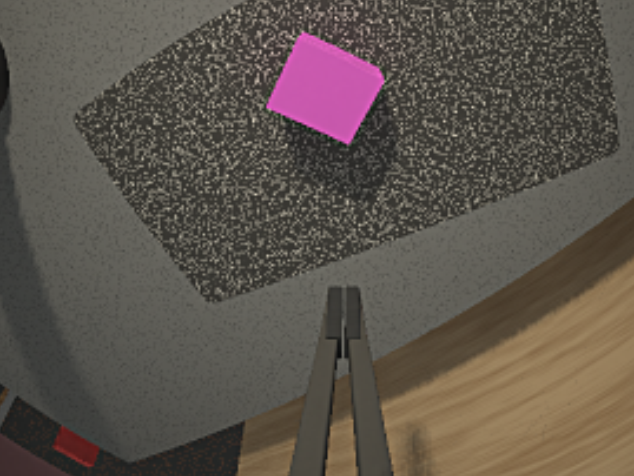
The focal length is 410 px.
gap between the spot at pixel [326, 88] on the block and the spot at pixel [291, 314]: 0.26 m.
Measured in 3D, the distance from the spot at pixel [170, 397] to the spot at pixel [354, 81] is 0.525 m.
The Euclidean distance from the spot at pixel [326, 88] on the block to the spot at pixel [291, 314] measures 0.26 m.
